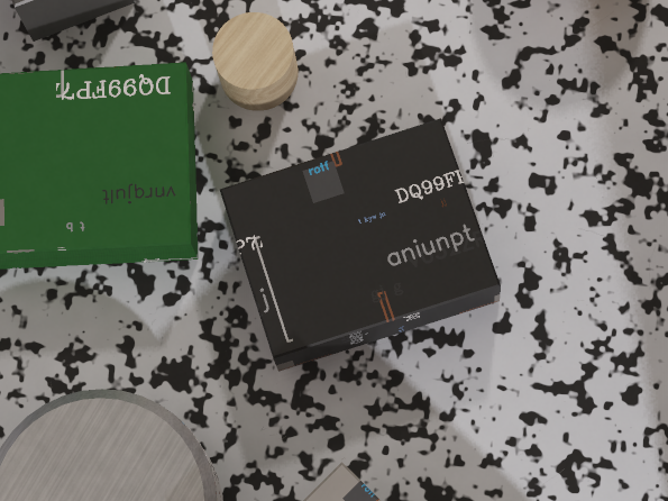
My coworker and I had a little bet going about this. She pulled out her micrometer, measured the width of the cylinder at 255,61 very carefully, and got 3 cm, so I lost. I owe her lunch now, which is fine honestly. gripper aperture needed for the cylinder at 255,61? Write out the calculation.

Real size ≈ 3.0 cm (given)
There's nothing to calculate: the width is 3.0 cm.
